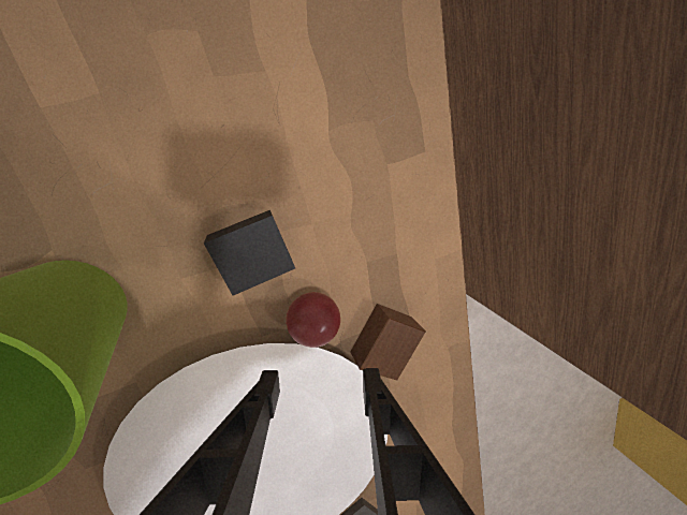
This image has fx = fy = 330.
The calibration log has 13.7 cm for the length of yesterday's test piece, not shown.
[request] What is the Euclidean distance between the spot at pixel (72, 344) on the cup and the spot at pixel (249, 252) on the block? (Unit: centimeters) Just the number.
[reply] 9.4
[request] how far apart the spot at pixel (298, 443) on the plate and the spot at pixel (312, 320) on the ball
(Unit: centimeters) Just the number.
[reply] 13.9
